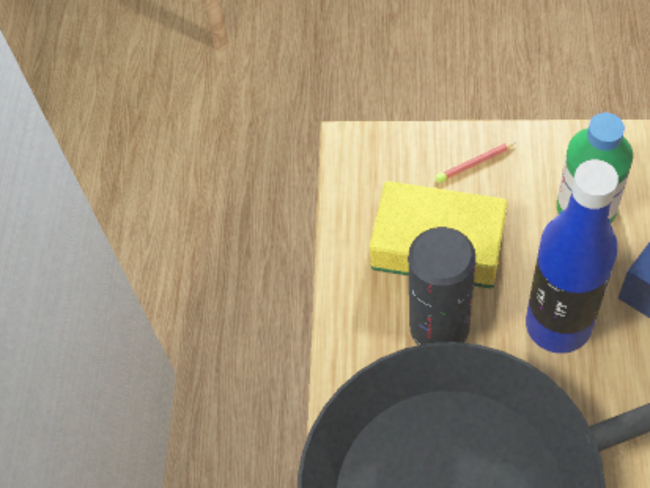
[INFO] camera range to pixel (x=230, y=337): 166.1 centimeters
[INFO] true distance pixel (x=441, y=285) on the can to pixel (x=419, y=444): 15.2 centimeters
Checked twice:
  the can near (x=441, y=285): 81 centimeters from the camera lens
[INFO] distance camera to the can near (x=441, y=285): 81 centimeters
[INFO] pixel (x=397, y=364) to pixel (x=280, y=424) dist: 73.6 centimeters
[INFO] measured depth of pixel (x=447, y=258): 81.7 centimeters
